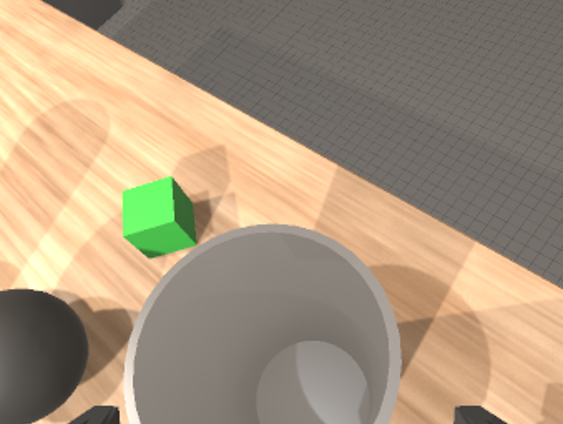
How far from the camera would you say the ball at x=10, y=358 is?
19.1 cm
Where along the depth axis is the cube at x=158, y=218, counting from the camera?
24.1 cm
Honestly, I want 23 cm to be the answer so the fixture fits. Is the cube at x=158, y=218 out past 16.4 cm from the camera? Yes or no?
Yes
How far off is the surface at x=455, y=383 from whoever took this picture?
19.8 cm
